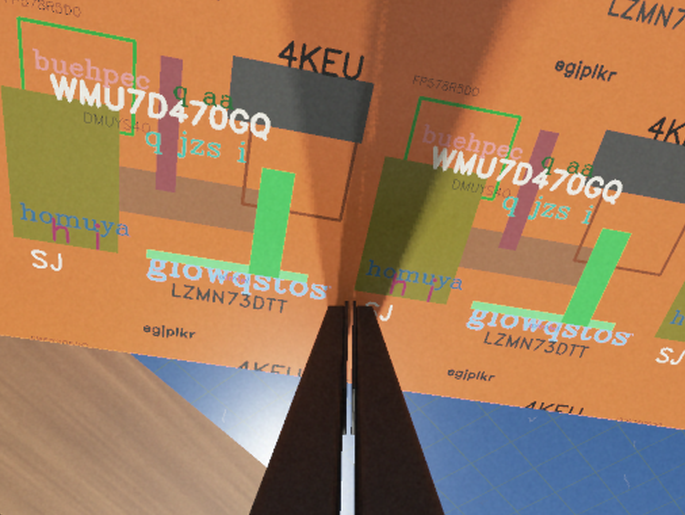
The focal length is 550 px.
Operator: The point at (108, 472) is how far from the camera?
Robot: That's 202 millimetres.
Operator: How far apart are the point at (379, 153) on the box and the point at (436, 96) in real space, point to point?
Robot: I'd say 16 millimetres.
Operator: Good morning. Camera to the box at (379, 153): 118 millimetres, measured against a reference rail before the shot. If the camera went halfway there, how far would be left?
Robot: That would be 59 millimetres.
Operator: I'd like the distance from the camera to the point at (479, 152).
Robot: 118 millimetres from the camera.
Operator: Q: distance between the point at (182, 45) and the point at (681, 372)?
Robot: 147 millimetres
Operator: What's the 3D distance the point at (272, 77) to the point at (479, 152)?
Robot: It comes to 46 millimetres.
